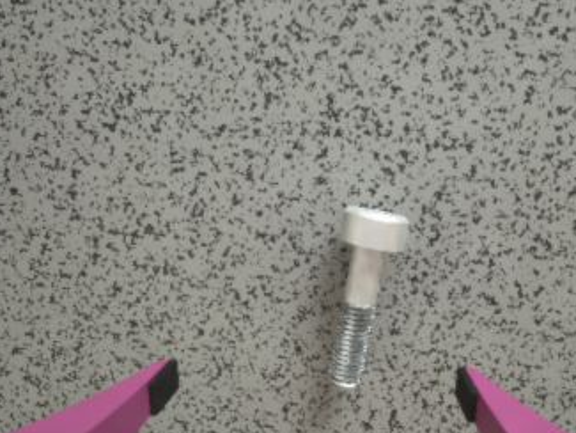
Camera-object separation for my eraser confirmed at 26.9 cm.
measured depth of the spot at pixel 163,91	15.6 cm
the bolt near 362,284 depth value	13 cm
